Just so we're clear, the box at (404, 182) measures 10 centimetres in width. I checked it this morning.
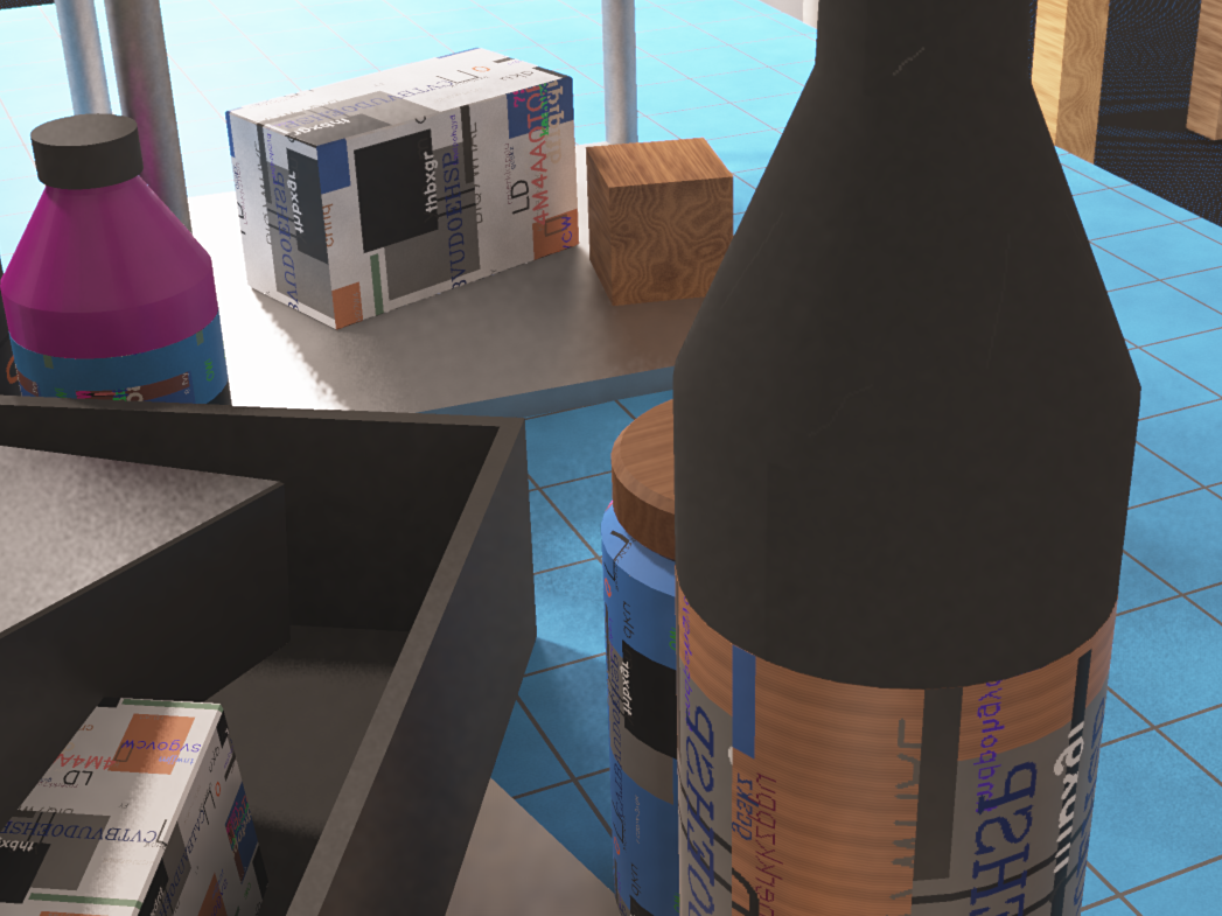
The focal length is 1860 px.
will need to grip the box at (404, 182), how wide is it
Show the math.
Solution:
Real size ≈ 10.0 cm, as given
Answer: 10.0 cm
